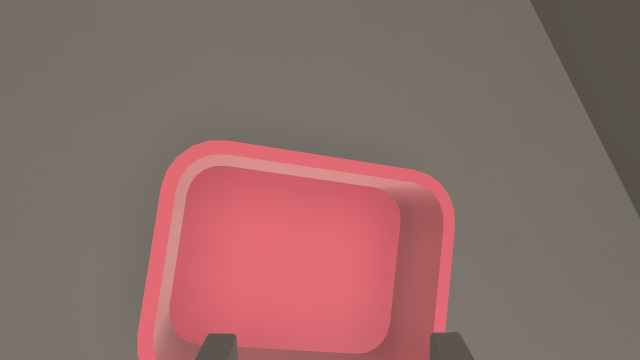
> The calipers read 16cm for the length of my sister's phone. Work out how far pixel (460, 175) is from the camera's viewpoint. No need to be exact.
32cm
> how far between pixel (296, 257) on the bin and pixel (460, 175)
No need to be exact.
14cm
